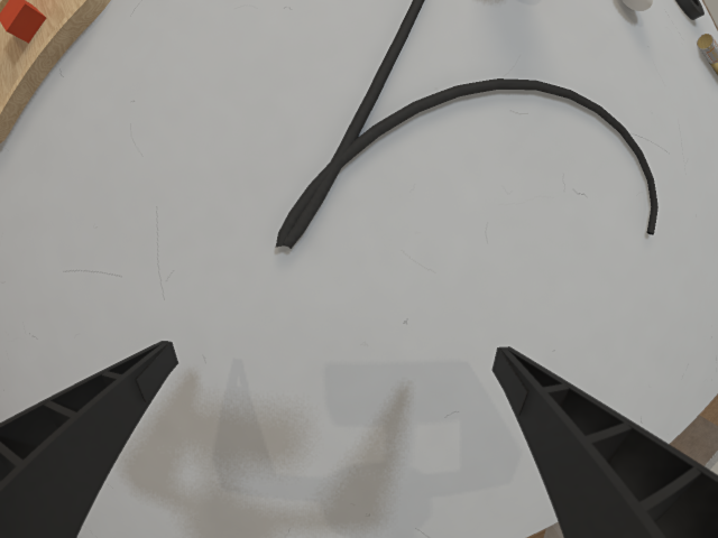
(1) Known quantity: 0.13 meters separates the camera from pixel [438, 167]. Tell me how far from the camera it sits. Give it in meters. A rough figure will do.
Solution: 0.13 meters.
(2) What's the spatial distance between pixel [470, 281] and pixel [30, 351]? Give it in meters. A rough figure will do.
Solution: It comes to 0.3 meters.
